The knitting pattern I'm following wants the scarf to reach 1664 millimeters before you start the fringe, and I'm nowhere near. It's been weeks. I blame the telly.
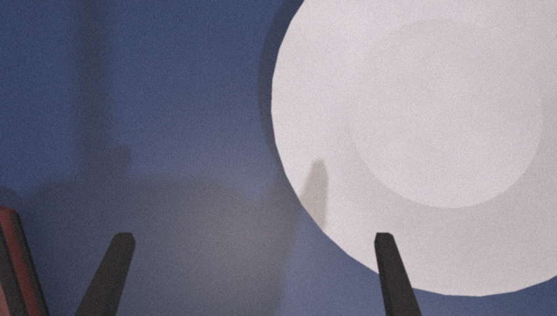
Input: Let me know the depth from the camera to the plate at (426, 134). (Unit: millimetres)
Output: about 182 millimeters
